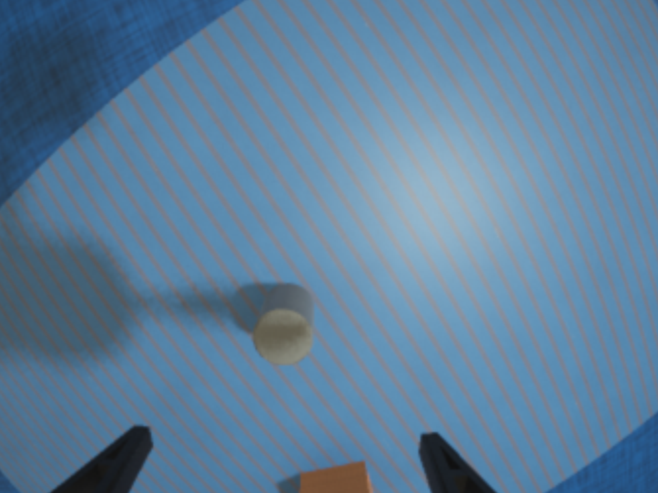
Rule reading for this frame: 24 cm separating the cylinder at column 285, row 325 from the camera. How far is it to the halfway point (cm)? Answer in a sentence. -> That would be 12 cm.
